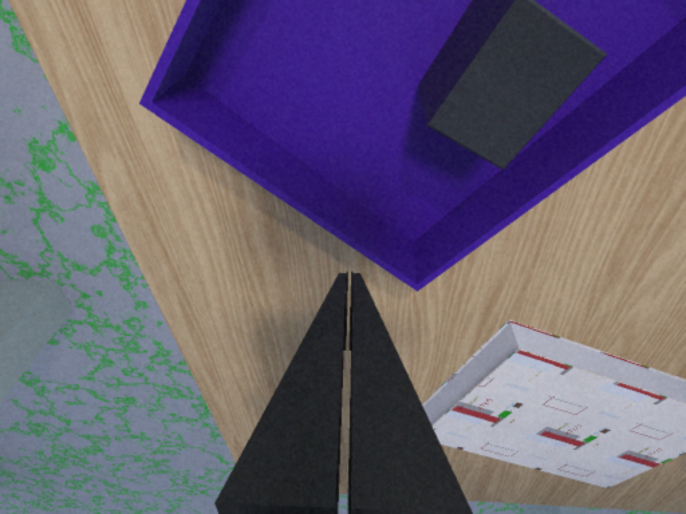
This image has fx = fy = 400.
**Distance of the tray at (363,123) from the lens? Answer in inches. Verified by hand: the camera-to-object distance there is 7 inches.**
7 inches

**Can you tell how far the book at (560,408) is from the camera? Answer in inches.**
11 inches

